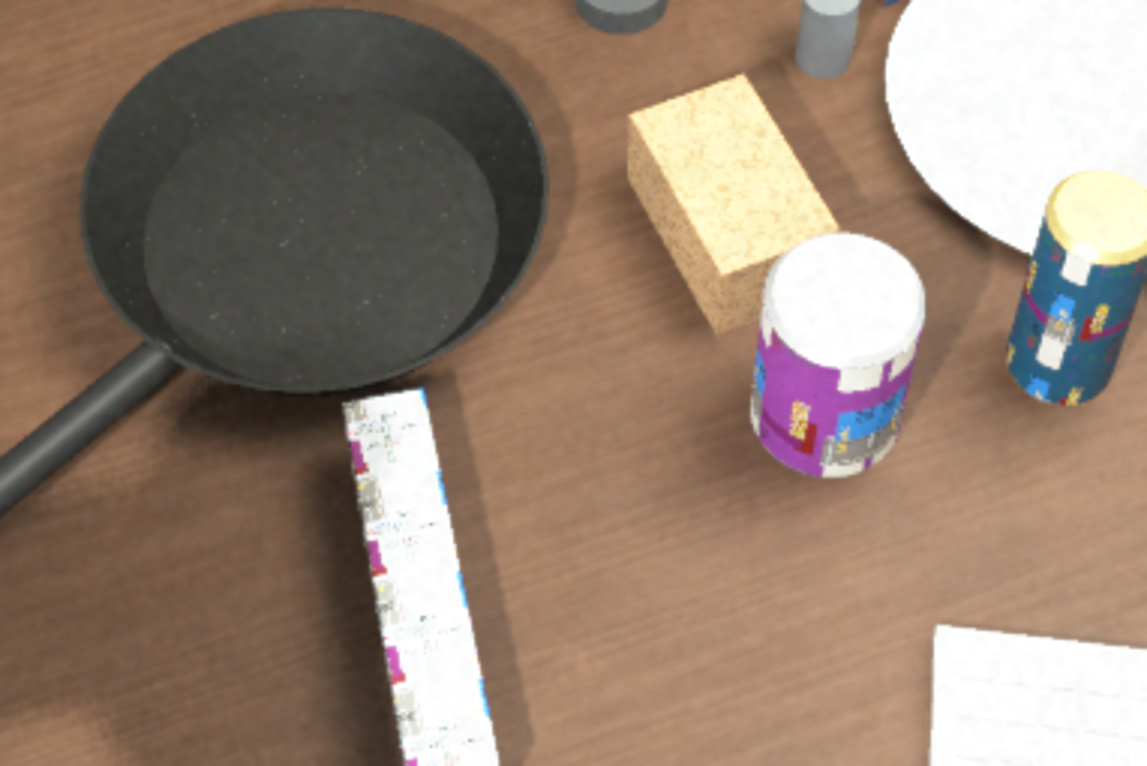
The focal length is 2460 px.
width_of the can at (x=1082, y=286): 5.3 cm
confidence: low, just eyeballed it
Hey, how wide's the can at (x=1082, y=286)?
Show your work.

Distance from the camera: about 115.0 cm
Opposite edges: (1027, 269), (1135, 305)
Apparent span = sqrt((1135 - 1027)^2 + (305 - 269)^2) = 114 px
Actual span = distance from the camera * apparent span / focal length = 115.0 * 114 / 2460 = 5.3 cm
